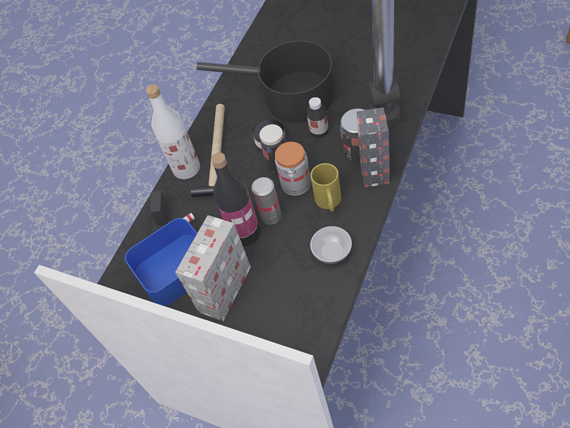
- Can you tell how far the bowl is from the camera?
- 1.59 m
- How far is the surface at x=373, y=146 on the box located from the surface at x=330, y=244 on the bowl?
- 0.25 m
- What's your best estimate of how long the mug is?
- 0.11 m
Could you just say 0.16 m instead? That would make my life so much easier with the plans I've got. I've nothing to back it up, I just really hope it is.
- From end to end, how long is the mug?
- 0.11 m
